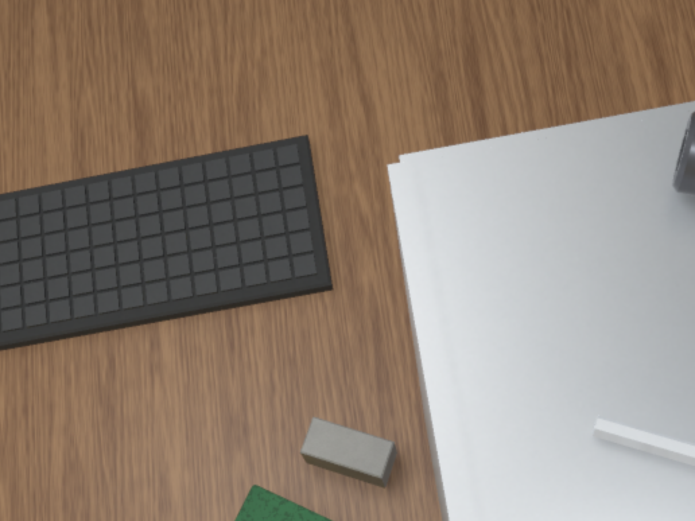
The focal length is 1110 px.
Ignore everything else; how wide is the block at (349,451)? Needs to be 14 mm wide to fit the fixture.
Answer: 32 mm
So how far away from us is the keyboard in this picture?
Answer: 860 mm
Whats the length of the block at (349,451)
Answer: 63 mm
